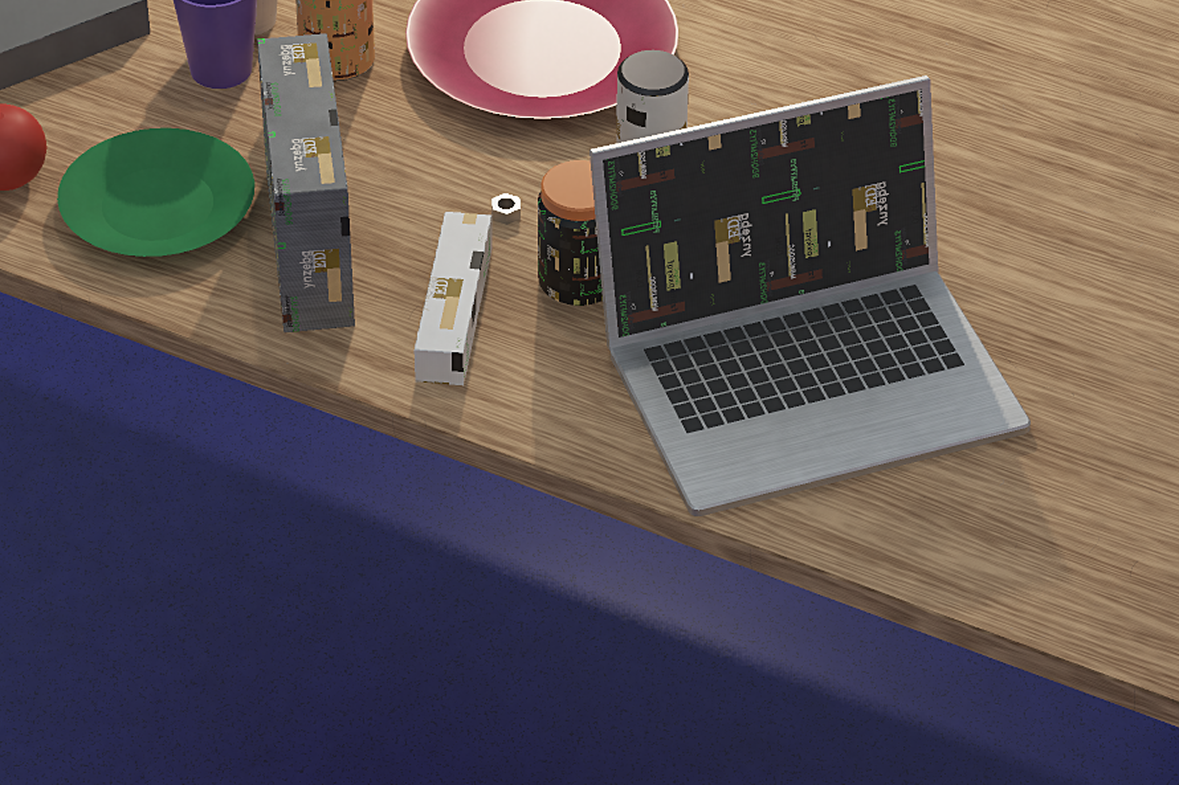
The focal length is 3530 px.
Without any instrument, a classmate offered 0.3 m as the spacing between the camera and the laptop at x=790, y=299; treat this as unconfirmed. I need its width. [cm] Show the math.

Depth ≈ 318.2 cm
Opposite edges: (607, 342), (937, 259)
Apparent size = √((937 − 607)² + (342 − 259)²) = 340 px
True size = depth × apparent size / focal length = 318.2 × 340 / 3530 = 30.6 cm
